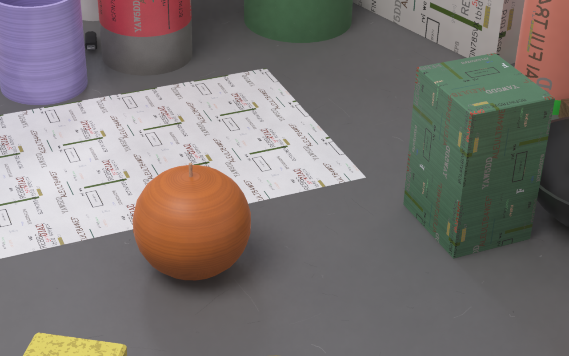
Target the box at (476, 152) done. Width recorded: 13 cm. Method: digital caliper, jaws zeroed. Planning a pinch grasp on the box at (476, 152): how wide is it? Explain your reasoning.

True size ≈ 13.0 cm, as given
So the width is 13.0 cm.
